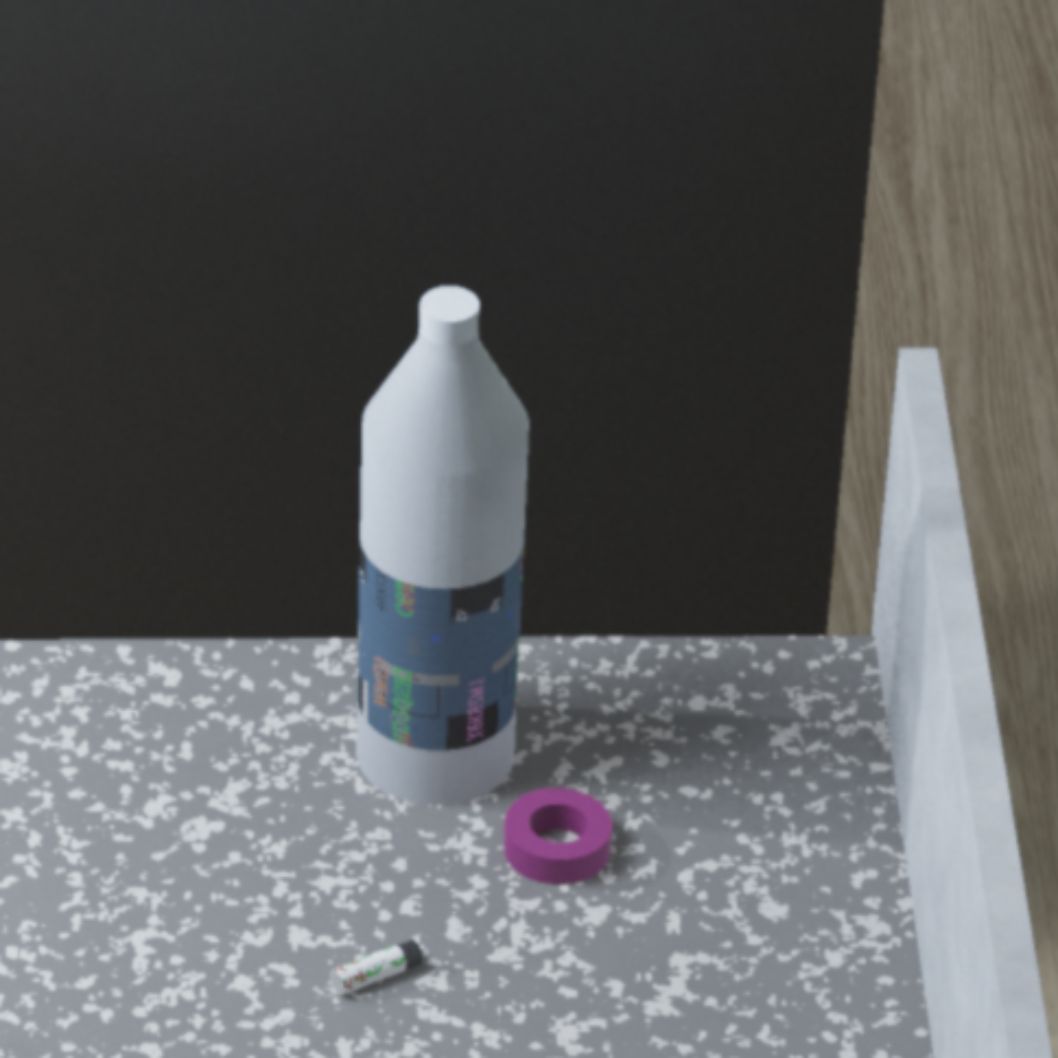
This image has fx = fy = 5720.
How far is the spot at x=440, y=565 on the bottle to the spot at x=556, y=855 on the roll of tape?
0.6 feet
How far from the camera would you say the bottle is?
10 feet
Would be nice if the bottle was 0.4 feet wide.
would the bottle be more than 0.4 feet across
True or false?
false
